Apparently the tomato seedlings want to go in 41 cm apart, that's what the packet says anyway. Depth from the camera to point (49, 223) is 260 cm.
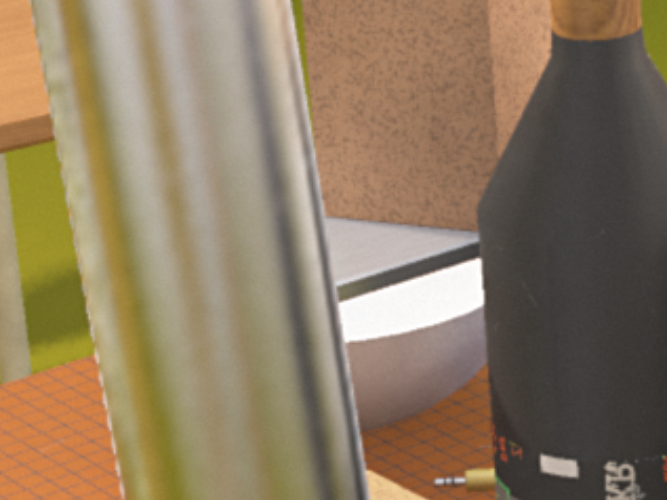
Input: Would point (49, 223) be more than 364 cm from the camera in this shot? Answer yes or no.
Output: no
